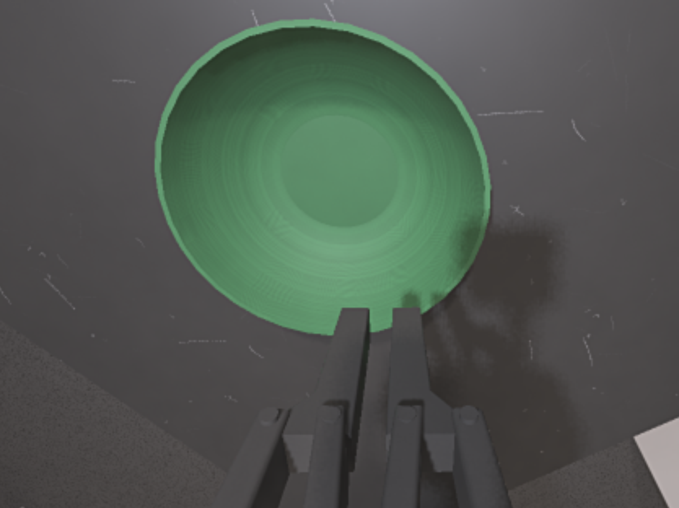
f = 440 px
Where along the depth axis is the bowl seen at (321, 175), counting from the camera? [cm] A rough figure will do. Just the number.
29

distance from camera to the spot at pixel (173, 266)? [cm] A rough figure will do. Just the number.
35

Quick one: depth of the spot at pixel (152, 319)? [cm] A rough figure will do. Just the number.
38

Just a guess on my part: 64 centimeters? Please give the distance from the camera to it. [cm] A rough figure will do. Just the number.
38

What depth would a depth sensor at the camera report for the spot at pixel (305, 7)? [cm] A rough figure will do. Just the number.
25

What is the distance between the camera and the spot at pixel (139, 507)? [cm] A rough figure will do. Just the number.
182

